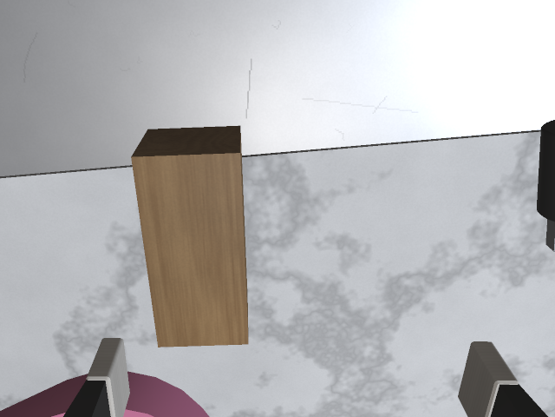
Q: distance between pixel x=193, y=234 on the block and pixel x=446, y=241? 11.9 cm
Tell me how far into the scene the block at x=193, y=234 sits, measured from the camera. About 18.5 cm.
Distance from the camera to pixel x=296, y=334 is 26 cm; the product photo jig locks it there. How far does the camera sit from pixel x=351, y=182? The depth is 22.5 cm.
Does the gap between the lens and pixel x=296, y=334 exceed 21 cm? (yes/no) yes
